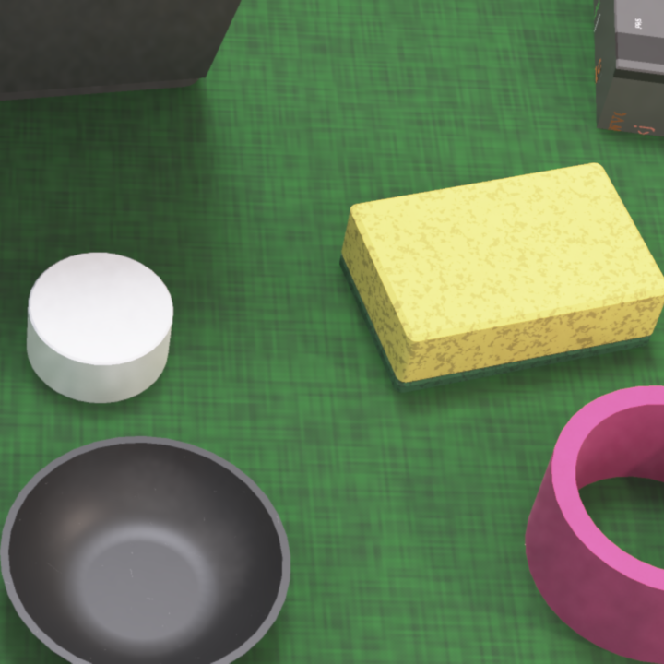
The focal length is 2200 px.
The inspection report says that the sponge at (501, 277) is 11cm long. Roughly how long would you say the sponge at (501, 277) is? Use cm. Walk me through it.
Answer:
Physical size ~ 11.0 cm (given)
Answer: 11.0 cm
